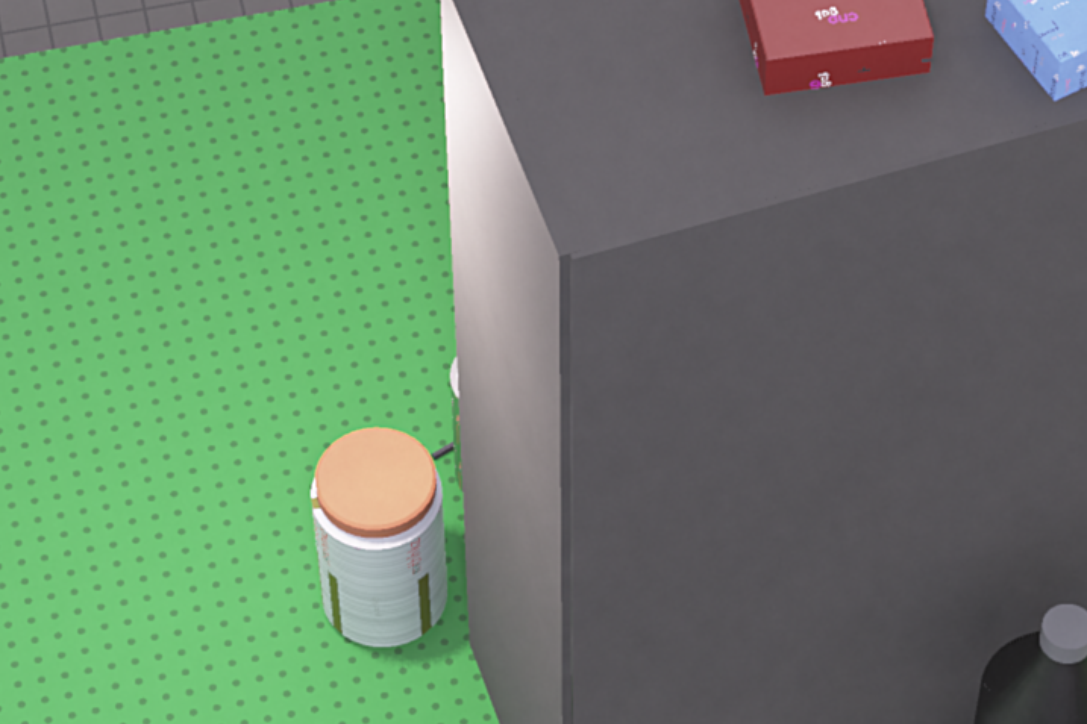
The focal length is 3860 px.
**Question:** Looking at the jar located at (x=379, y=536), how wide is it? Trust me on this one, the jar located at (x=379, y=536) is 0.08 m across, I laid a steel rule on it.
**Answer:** 0.08 m.

